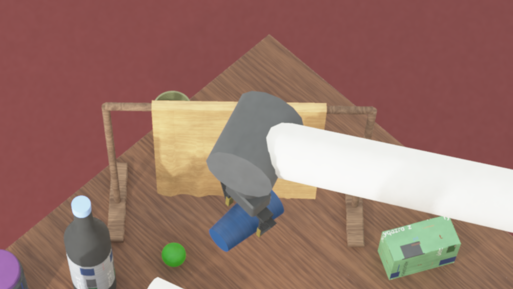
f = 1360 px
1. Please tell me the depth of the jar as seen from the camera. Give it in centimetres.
About 224 centimetres
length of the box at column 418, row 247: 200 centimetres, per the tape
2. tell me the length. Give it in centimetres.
200 centimetres can't be right. It looks like about 14 centimetres.
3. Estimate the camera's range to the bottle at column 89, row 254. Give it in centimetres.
About 222 centimetres
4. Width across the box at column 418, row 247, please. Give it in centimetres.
About 9 centimetres
